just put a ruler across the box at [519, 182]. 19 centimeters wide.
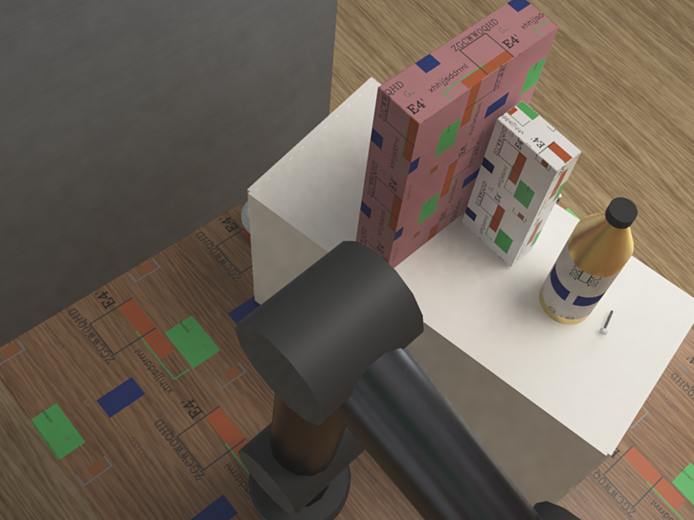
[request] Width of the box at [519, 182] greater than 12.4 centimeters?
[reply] Yes.
